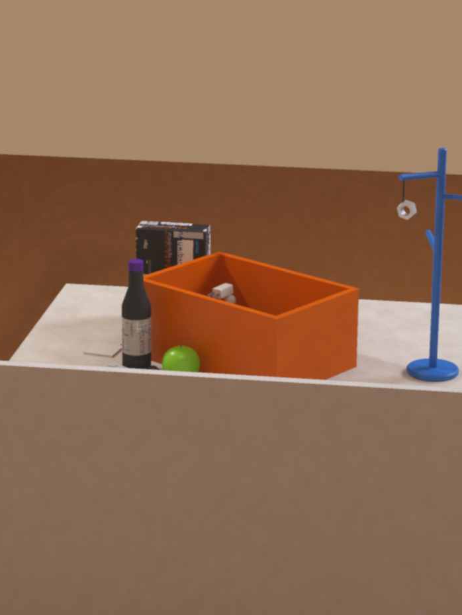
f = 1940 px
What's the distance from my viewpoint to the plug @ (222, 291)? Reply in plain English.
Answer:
It's roughly 4.07 m from the lens.
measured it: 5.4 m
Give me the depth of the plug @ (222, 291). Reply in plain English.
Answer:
The stated value is 5.4 m.
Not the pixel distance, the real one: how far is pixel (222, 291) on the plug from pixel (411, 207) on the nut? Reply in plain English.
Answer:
0.65 m
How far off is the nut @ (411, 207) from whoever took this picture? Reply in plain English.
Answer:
5.03 m from the camera.
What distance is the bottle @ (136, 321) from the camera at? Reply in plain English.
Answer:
It's 5.2 m away.
